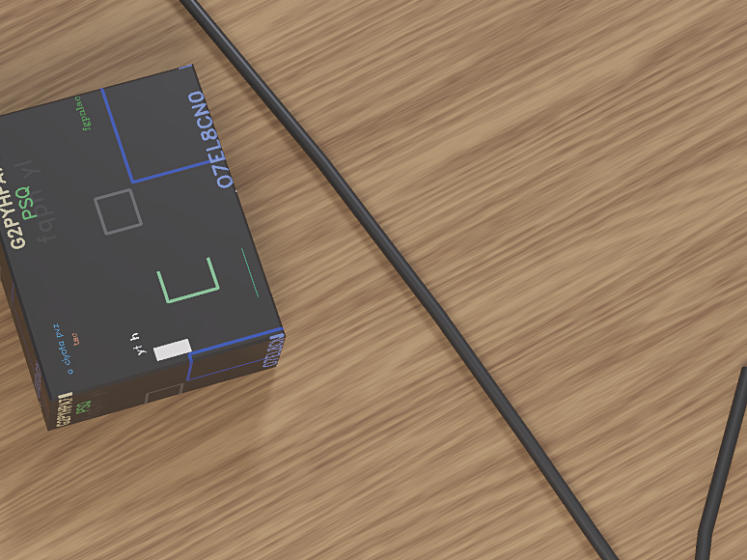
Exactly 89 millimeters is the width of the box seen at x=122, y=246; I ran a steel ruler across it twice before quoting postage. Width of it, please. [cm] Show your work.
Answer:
True size = 8.9 cm, as given
Answer: 8.9 cm
